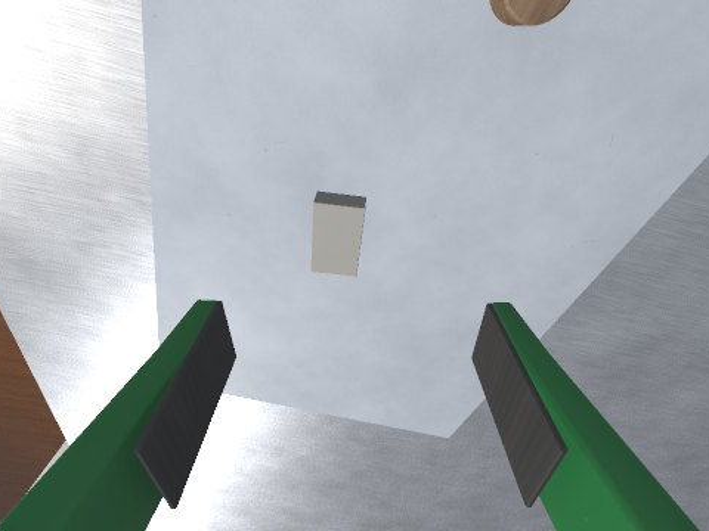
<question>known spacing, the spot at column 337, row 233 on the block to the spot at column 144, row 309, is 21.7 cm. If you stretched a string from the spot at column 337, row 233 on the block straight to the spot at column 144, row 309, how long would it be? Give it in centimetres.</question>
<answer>21.7 cm</answer>
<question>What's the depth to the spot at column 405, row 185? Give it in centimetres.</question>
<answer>24.4 cm</answer>
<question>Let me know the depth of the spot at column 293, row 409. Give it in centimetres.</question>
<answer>41.9 cm</answer>
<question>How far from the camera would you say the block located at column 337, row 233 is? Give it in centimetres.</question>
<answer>24.7 cm</answer>
